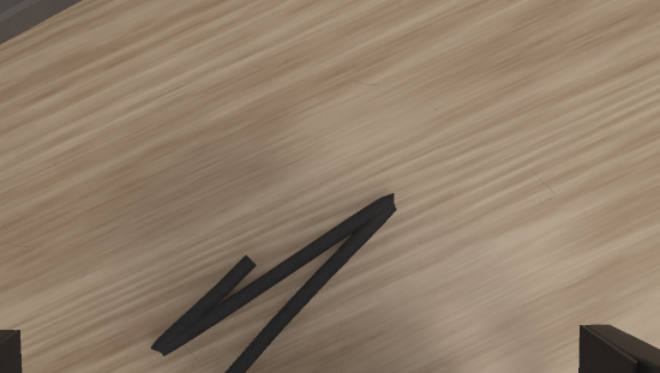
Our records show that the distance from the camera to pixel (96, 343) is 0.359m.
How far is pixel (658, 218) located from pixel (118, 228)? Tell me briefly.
The Euclidean distance from pixel (658, 218) to pixel (118, 228) measures 0.293m.
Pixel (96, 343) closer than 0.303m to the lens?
no
